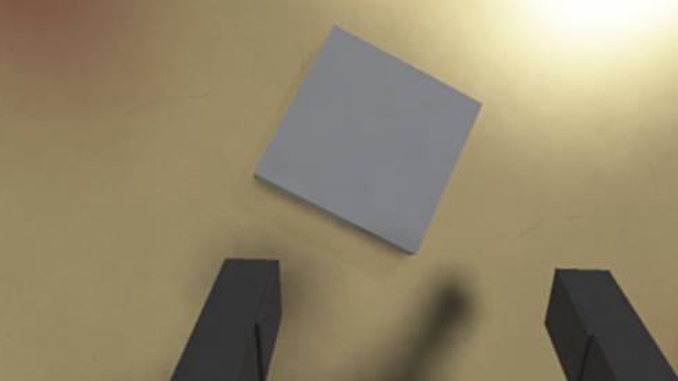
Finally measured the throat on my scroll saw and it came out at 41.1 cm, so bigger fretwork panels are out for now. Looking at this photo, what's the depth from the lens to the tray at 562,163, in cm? 16.2 cm
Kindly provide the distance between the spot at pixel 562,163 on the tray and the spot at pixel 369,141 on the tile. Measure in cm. 6.1 cm
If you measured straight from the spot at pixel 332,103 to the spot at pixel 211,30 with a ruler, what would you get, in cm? 4 cm
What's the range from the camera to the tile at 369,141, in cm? 14.7 cm
